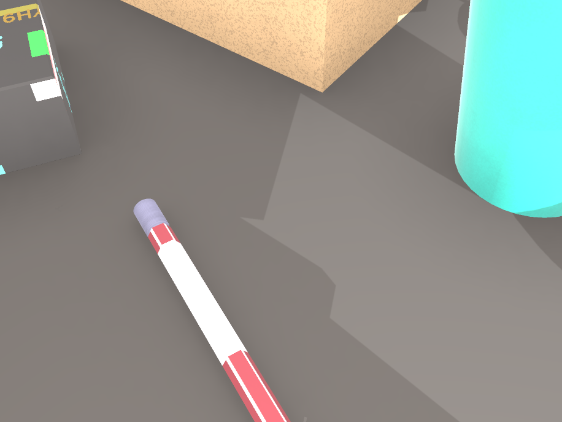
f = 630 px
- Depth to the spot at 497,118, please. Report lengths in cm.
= 19.4
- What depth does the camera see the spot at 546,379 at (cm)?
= 18.1
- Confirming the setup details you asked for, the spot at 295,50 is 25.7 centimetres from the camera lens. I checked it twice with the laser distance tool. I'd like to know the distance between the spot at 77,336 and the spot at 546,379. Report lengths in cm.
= 14
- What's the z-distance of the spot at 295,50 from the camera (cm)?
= 25.7
